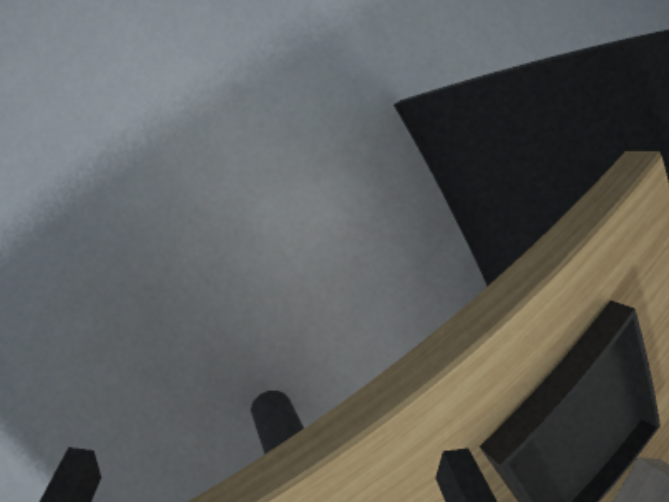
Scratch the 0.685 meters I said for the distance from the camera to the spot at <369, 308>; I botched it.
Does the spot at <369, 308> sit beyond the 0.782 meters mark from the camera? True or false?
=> true
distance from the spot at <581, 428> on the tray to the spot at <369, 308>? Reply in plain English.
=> Just about 0.763 meters.
